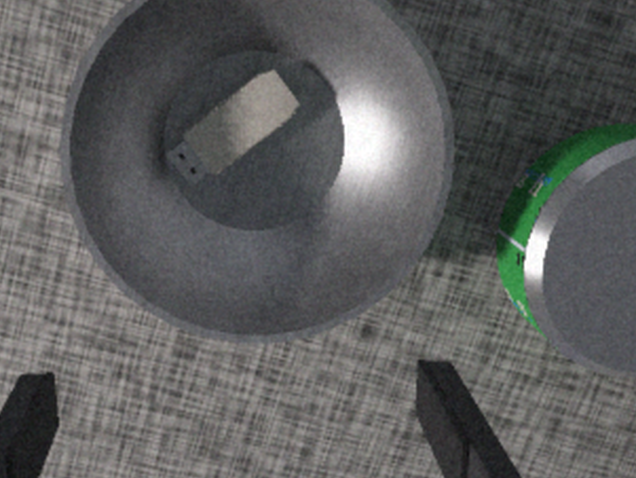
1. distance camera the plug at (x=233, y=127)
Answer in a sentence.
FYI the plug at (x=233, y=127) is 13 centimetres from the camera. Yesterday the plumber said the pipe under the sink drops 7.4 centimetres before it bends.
Along the camera's viewing axis, the plug at (x=233, y=127) is 13 centimetres out.
